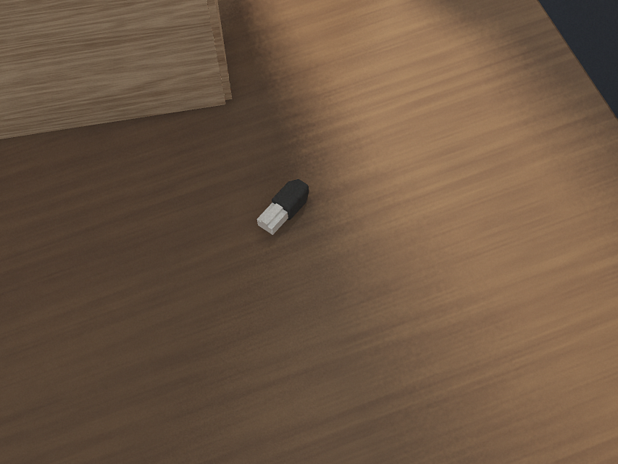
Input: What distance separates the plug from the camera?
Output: ~26.9 inches.
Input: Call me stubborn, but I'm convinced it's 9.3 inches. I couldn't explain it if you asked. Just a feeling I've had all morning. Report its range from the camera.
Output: ~26.9 inches.
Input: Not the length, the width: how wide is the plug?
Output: ~0.6 inches.
